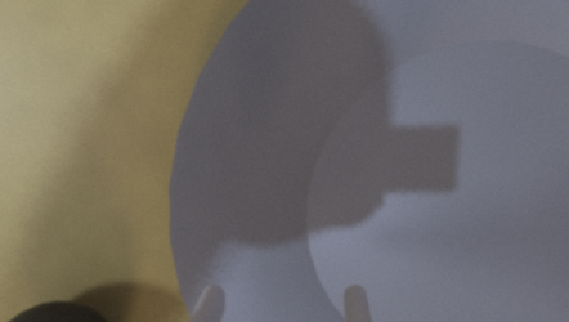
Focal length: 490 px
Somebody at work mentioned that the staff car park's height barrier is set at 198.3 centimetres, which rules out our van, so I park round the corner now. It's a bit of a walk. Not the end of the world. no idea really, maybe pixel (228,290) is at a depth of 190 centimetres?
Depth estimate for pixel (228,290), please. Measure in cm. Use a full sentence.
In camera coordinates, pixel (228,290) has a depth of 17.7 centimetres.
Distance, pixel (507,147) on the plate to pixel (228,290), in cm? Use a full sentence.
In the real scene, pixel (507,147) on the plate and pixel (228,290) are separated by 11.1 centimetres, point to point.
